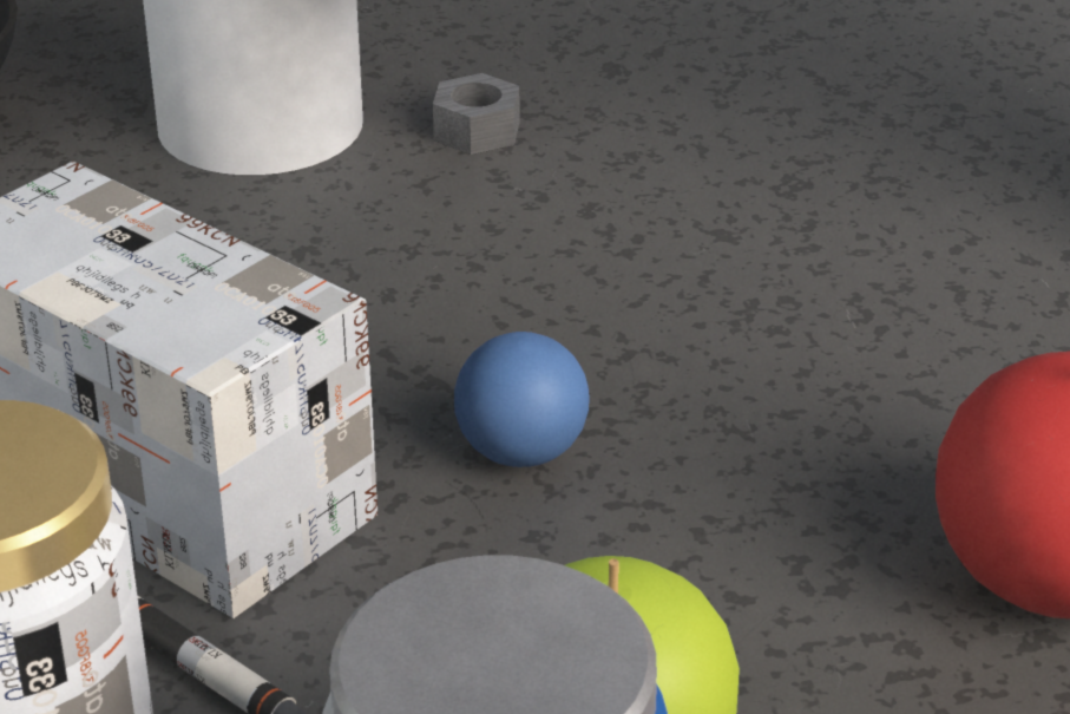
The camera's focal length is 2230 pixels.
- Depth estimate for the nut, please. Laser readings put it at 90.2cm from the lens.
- 90.2cm
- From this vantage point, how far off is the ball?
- approx. 71cm
